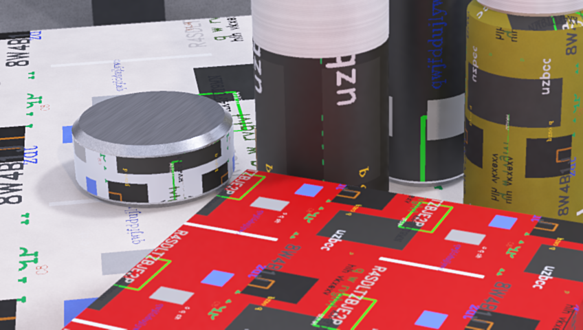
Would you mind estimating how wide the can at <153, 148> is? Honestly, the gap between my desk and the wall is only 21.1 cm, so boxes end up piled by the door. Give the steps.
Depth ≈ 79.7 cm
Edges: (73, 156), (234, 142)
Apparent size = √((234 − 73)² + (156 − 142)²) = 162 px
Focal length ≈ 1530 px
Real size = depth × apparent size ÷ focal length = 79.7 × 162 ÷ 1530 = 8.4 cm
